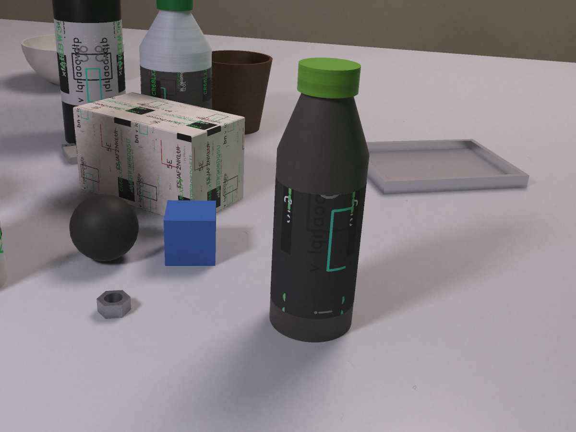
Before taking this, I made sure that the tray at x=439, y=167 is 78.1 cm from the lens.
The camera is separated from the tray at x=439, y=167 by 78.1 cm.
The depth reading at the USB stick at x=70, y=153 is 74.4 cm.
